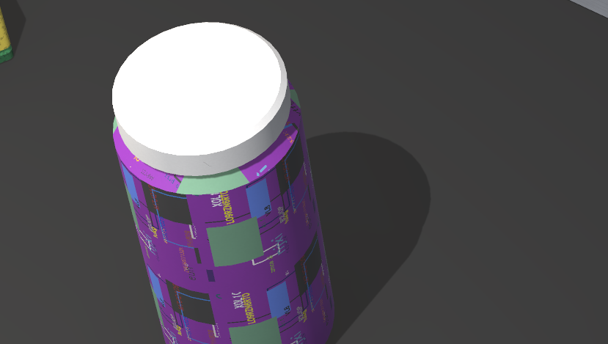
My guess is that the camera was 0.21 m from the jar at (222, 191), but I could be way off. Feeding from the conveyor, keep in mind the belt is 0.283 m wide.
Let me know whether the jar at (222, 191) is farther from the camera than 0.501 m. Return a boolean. true
